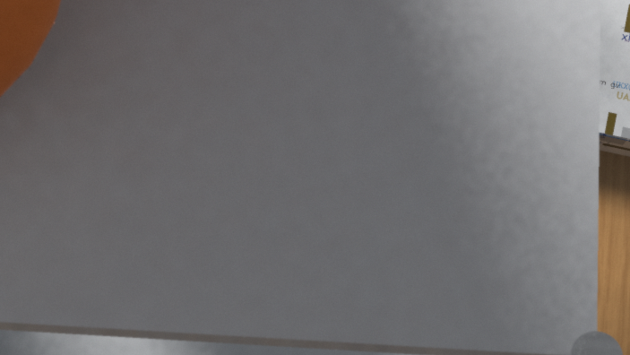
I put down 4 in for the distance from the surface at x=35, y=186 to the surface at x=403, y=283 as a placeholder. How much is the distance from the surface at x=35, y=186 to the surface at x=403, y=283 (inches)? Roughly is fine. approx 3 in
